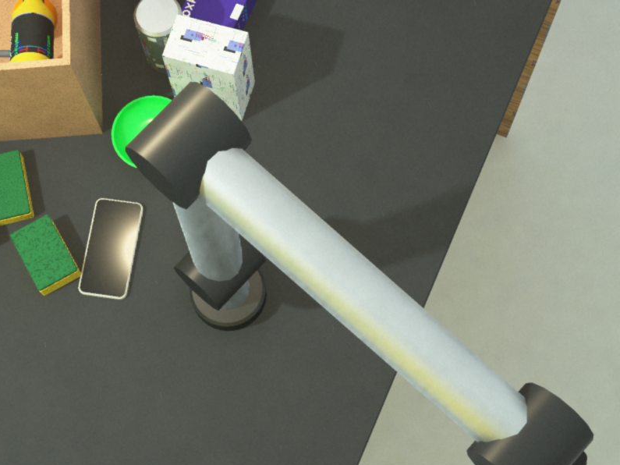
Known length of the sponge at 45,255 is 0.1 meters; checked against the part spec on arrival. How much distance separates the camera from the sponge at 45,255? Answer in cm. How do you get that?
True span: about 10.0 cm (your figure)
Edge pixels: (28, 224), (62, 285)
Span in the image = sqrt((62 - 28)^2 + (285 - 224)^2) = 70 px
Focal length: about 1140 px
Distance from the camera = focal length * true span / span in the image = 1140 * 10.0 / 70 = 162.9 cm
